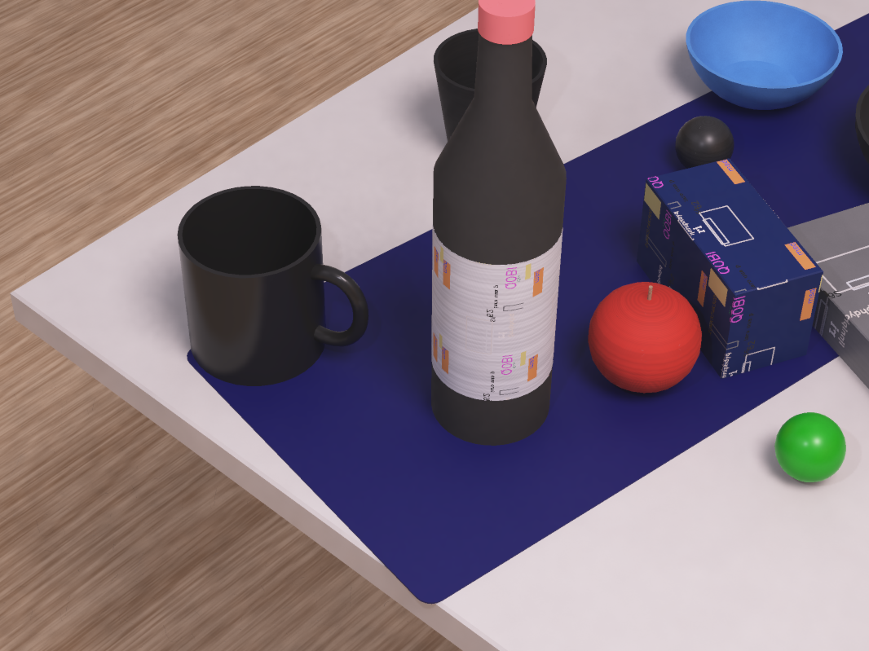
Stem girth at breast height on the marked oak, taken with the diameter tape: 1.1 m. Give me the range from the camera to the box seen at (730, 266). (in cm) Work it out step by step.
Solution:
True size ≈ 14.9 cm
Endpoints: (664, 174), (795, 357)
Size in pixels = √((795 − 664)² + (357 − 174)²) = 225 px
Focal length ≈ 1780 px
Depth = focal length × true size ÷ size in pixels = 1780 × 14.9 ÷ 225 = 117.9 cm
